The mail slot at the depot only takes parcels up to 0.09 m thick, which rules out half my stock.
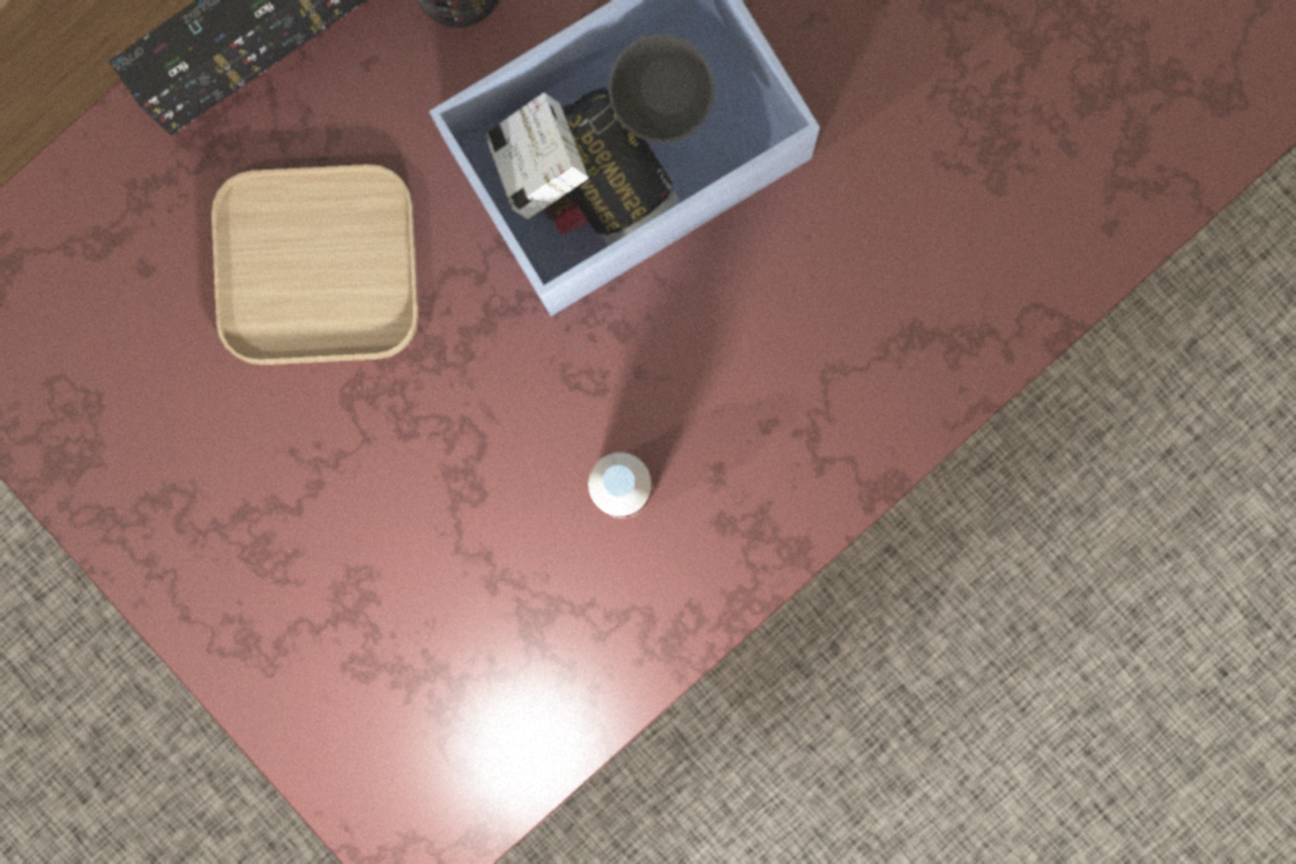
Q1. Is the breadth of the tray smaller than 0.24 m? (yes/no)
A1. Yes.

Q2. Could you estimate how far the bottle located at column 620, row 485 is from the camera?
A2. Approximately 3.18 m.

